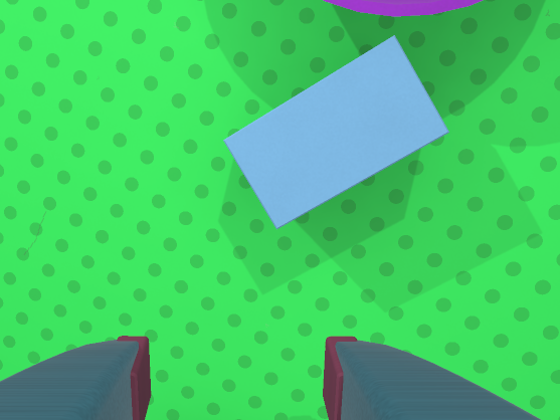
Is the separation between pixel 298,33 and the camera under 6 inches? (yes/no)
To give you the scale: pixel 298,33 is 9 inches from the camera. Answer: no
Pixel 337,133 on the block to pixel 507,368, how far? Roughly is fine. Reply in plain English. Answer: 5 inches
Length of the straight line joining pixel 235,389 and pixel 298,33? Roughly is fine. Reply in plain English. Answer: Straight line: 7 inches.
